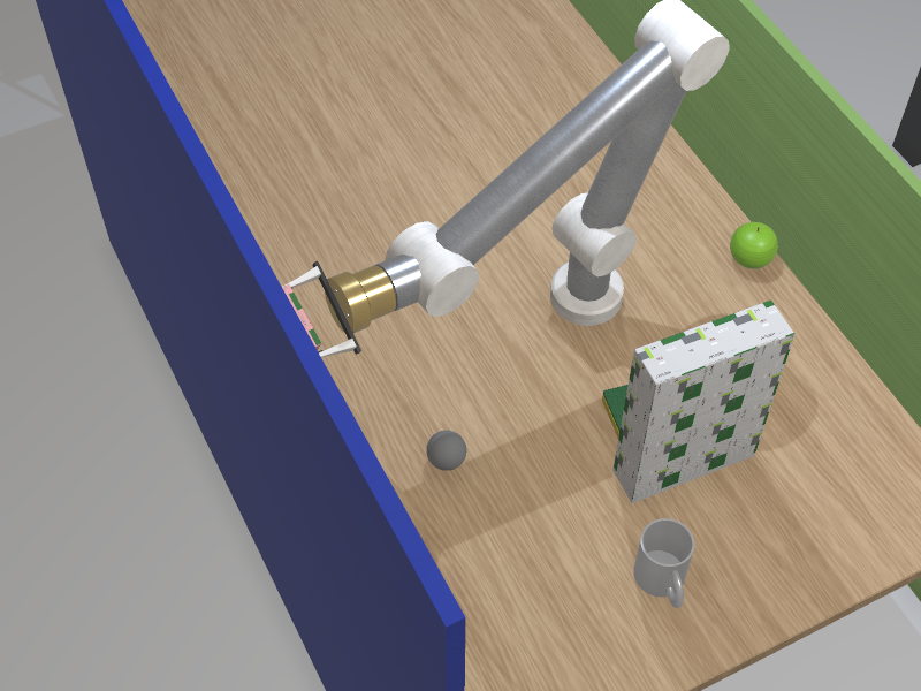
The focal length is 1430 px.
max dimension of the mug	11 cm
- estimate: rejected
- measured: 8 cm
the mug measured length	8 cm
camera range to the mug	147 cm
